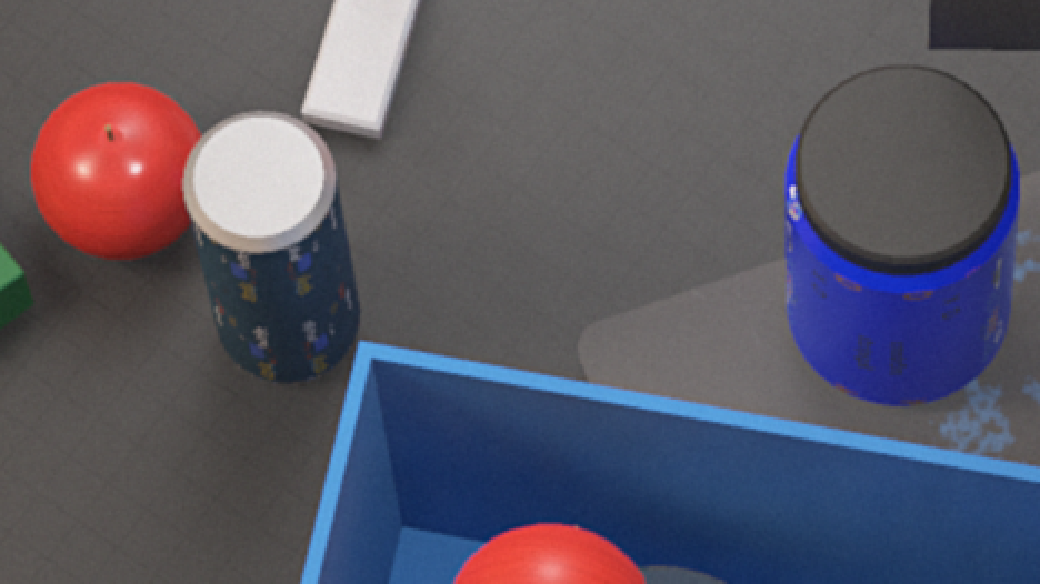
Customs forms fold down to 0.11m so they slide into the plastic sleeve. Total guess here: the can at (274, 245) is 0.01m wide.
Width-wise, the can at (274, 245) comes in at 0.05m.
